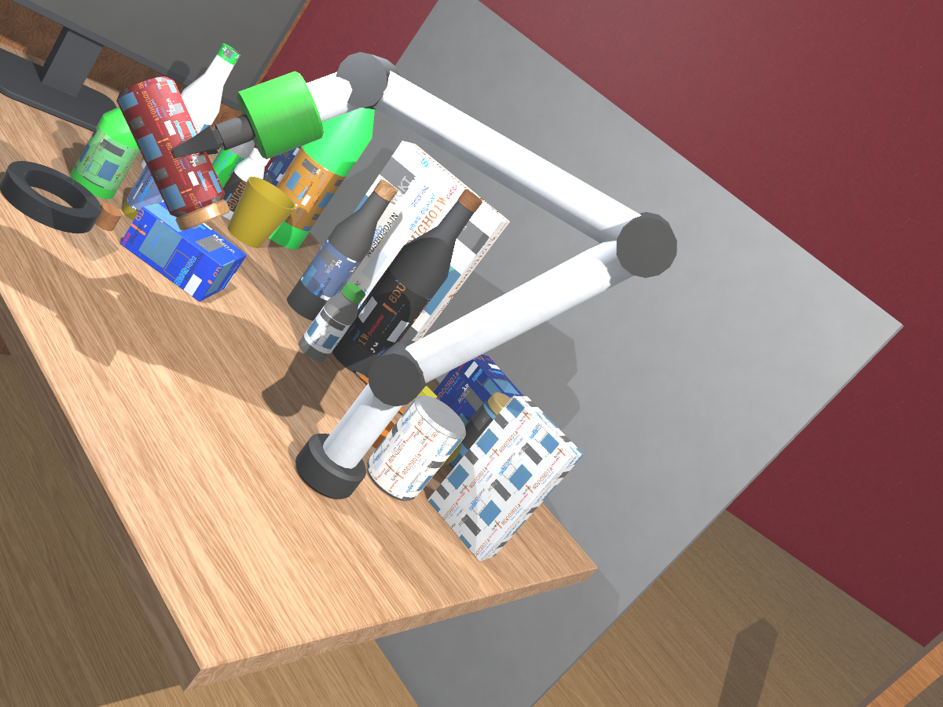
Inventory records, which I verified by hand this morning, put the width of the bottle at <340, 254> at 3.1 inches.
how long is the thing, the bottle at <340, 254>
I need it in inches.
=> It's 12.5 inches long.
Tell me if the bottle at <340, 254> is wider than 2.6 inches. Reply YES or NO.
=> YES
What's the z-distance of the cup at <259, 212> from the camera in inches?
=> Depth: 69.6 inches.
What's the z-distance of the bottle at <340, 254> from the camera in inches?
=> It's 64.8 inches away.
